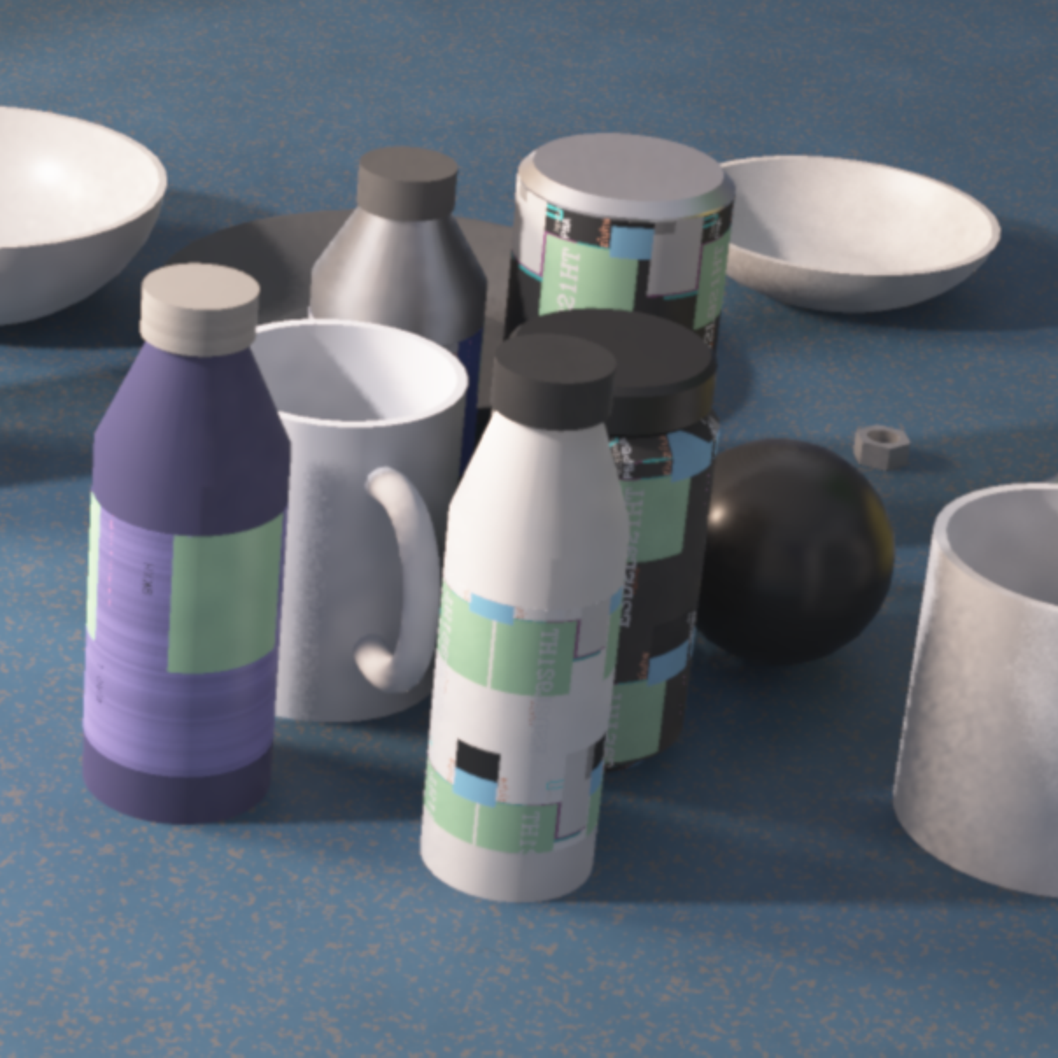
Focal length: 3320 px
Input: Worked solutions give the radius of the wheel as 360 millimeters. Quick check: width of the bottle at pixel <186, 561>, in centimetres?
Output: 5
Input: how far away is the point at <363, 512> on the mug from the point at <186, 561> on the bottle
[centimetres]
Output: 7.8
